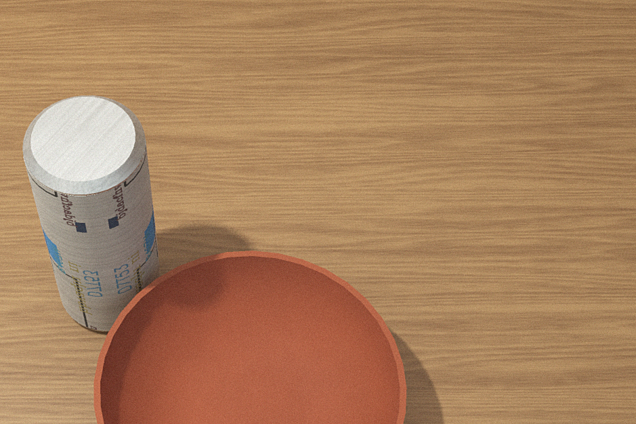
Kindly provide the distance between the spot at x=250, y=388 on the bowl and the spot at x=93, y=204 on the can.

13.9 cm

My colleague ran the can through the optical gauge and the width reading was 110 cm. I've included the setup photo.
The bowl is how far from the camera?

59.3 cm

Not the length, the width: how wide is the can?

I think there's been a mix-up: it looks like 5.1 cm, not 110 cm.

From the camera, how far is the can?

51 cm

